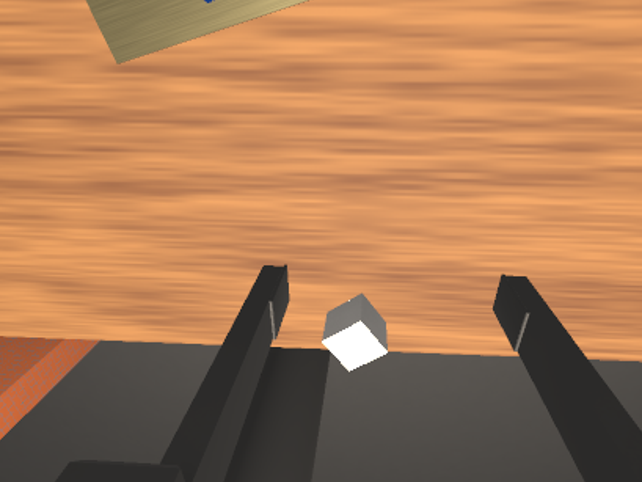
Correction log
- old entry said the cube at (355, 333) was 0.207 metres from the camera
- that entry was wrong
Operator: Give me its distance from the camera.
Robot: Roughly 0.176 metres
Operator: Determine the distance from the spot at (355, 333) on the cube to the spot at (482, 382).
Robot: Roughly 1.504 metres
